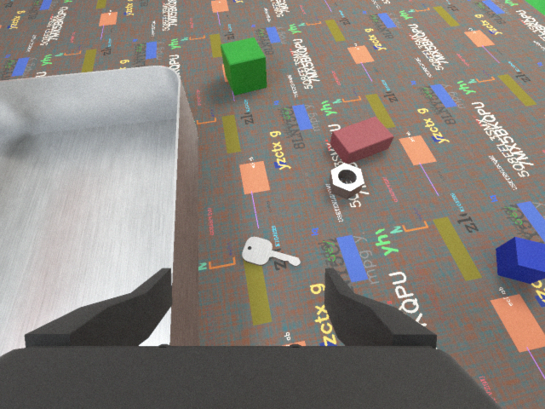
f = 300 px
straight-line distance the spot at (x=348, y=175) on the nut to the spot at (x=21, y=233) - 351 millimeters
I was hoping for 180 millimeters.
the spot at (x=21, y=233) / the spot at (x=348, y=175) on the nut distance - 351 millimeters
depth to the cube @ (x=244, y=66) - 383 millimeters
